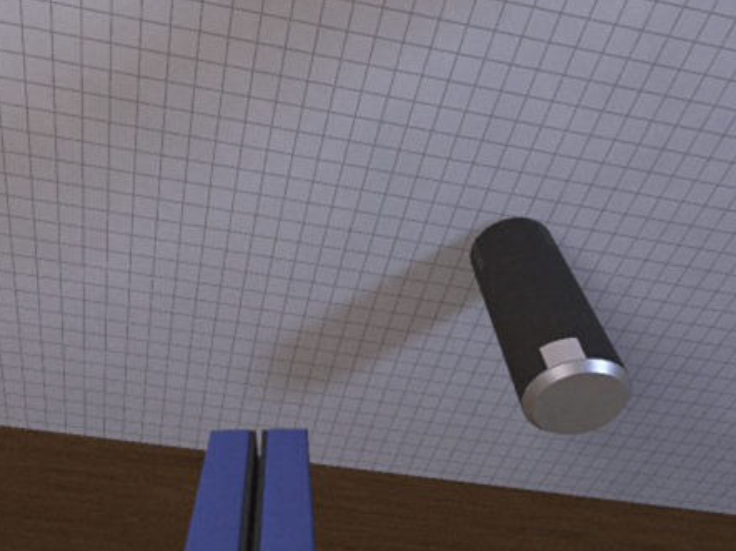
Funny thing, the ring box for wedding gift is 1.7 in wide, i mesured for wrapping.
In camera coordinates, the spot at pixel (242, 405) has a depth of 19.9 in.
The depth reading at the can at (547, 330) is 13 in.
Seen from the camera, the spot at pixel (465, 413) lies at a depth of 20.8 in.
